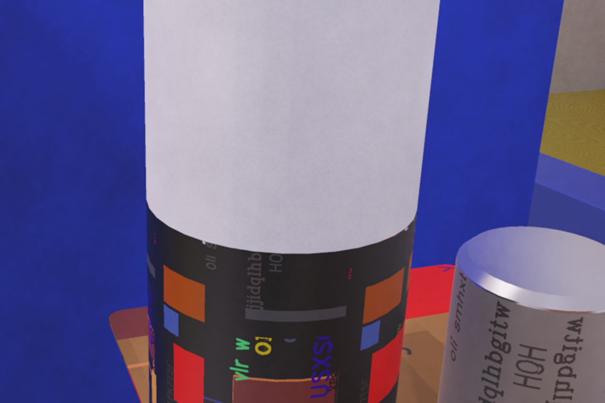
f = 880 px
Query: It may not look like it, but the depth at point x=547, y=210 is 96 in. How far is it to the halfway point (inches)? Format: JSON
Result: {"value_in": 48}
